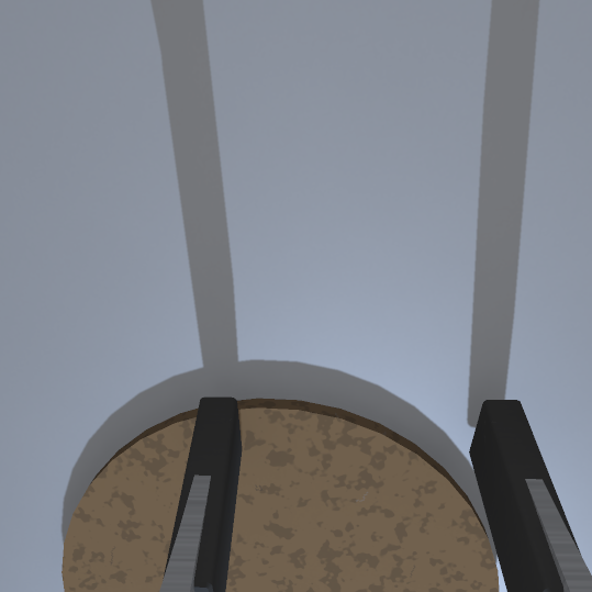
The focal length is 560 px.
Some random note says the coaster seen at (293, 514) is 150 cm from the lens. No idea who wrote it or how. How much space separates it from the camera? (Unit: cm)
12.1
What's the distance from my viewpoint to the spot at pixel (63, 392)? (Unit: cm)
12
